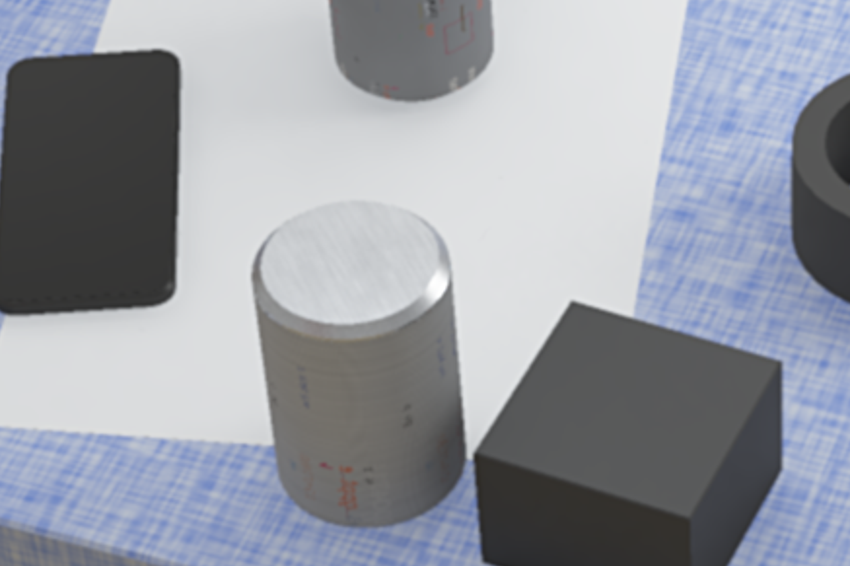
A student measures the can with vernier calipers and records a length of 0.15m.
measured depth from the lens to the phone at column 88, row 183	1.92m.
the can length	0.15m.
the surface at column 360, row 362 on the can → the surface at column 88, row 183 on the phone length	0.3m.
